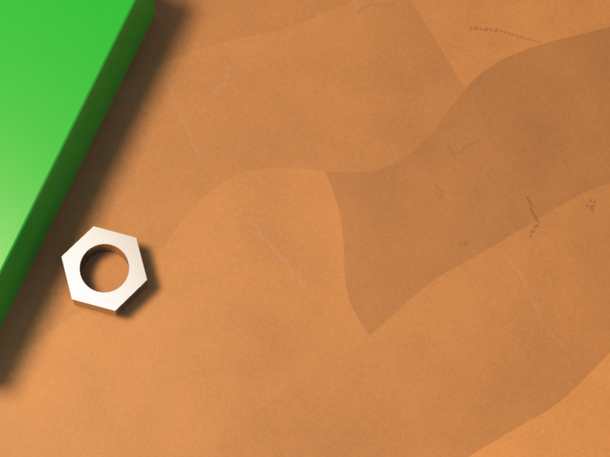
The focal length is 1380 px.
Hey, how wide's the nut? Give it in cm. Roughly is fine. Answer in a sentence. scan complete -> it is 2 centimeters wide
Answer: Edge to edge, the nut spans 2 centimeters.
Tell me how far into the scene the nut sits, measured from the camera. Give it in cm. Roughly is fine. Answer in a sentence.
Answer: The depth at the nut is 36 centimeters.
